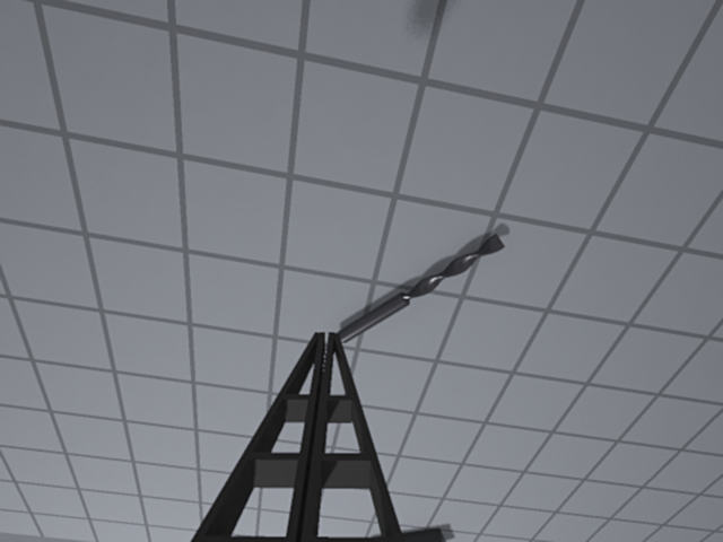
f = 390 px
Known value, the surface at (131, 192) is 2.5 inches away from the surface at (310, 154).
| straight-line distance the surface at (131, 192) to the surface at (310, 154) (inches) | 2.5 |
